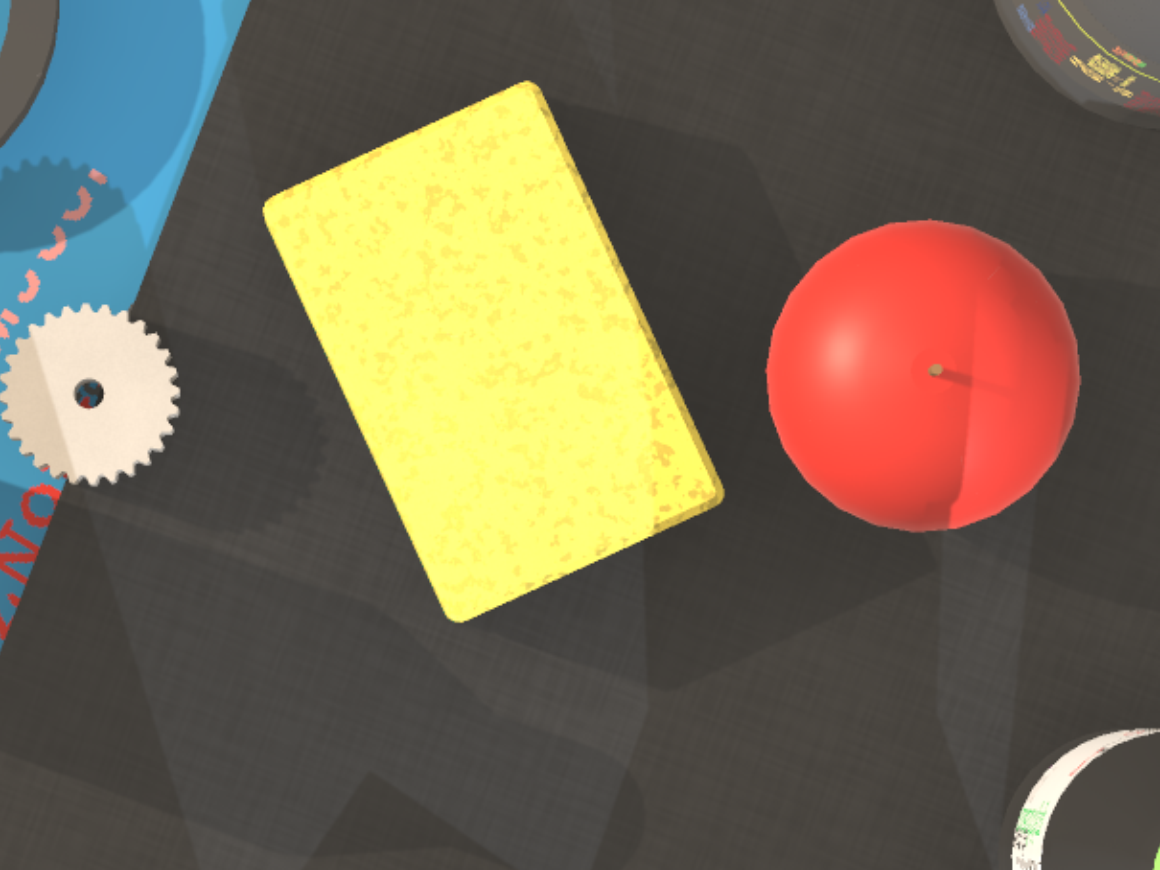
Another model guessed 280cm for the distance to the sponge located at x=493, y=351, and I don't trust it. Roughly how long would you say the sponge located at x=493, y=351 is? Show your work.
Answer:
Depth: about 197.9 cm
Endpoints: (395, 140), (589, 563)
Apparent size = sqrt((589 - 395)^2 + (563 - 140)^2) = 465 px
Focal length: about 8600 px
True size = depth * apparent size / focal length = 197.9 * 465 / 8600 = 10.7 cm
